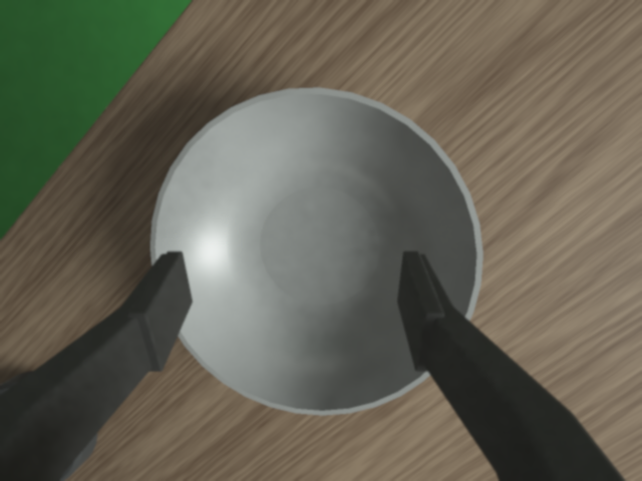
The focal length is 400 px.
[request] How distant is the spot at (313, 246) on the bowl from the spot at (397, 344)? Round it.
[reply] 0.08 metres.
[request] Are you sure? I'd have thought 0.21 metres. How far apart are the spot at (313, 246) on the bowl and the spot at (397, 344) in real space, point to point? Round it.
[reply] 0.08 metres.
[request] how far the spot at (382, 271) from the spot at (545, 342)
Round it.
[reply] 0.11 metres.
